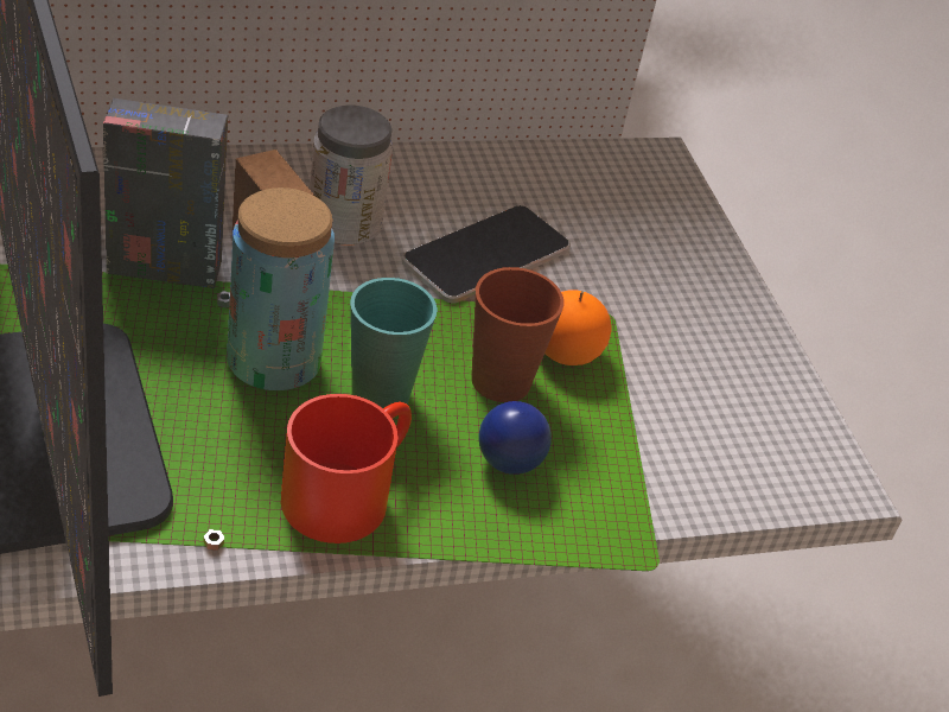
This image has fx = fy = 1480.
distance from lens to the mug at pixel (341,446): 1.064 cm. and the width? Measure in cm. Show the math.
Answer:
1.064 cm can't be right, so I'll go by the picture.
Depth: about 106.4 cm
Opposite edges: (284, 460), (391, 476)
Apparent size = sqrt((391 - 284)^2 + (476 - 460)^2) = 108 px
Physical size = depth * apparent size / focal length = 106.4 * 108 / 1480 = 7.8 cm
